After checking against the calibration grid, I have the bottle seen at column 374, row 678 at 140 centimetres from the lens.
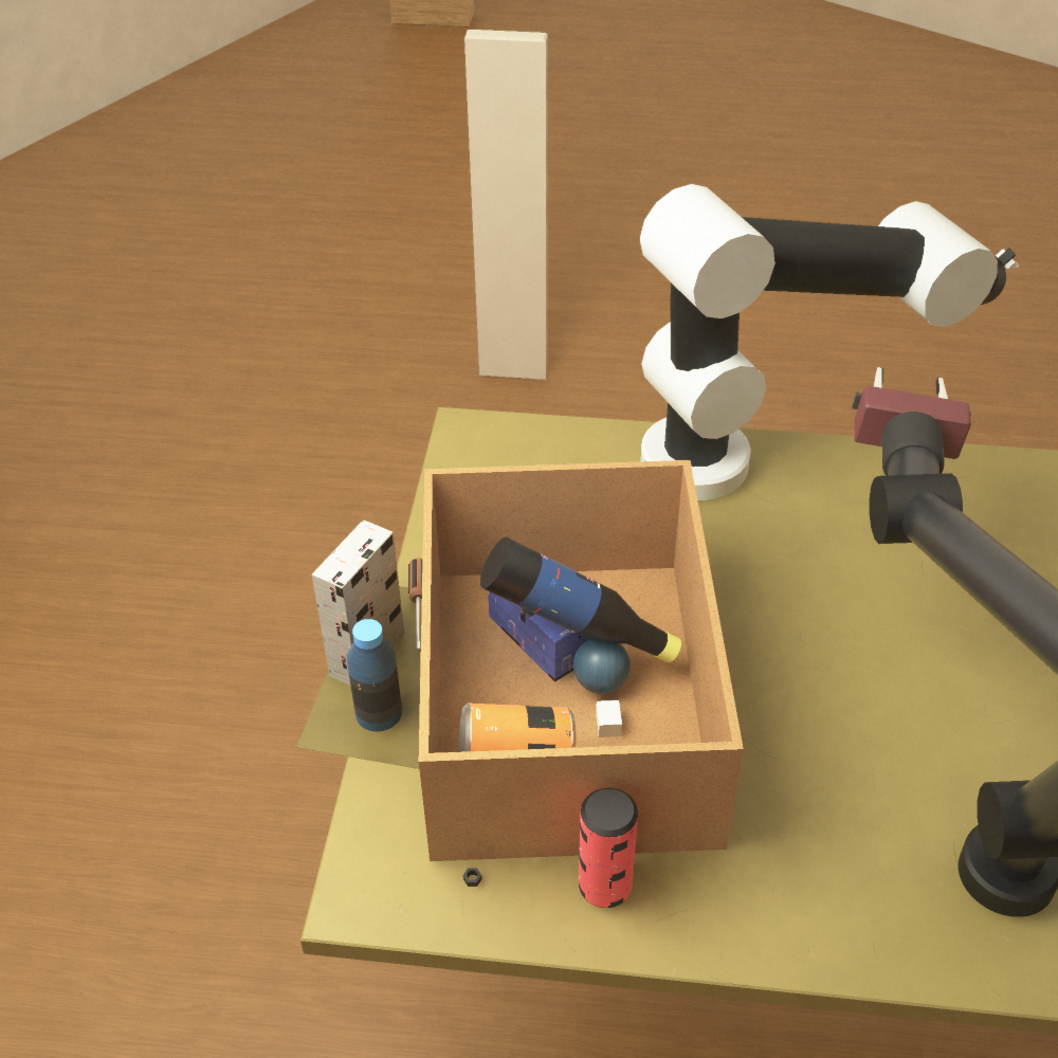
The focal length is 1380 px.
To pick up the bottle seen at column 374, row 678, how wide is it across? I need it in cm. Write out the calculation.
Distance = 140.0 cm (your figure)
Endpoints: (349, 678), (397, 672)
Apparent size = √((397 − 349)² + (678 − 672)²) = 48 px
Real size = distance × apparent size ÷ focal length = 140.0 × 48 ÷ 1380 = 4.9 cm
